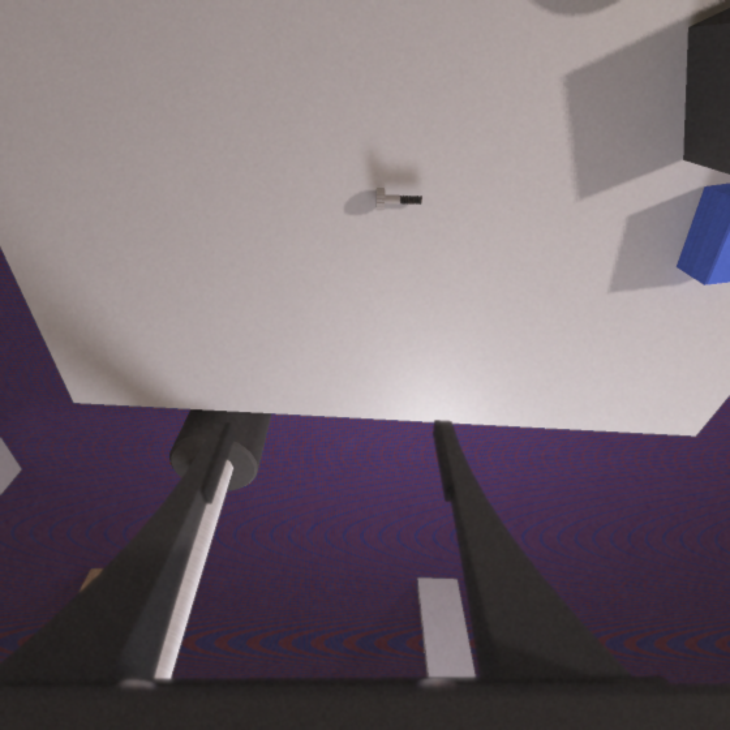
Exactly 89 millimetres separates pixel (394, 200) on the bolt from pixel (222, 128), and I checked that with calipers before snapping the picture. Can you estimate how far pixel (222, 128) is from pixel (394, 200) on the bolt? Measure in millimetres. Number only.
89
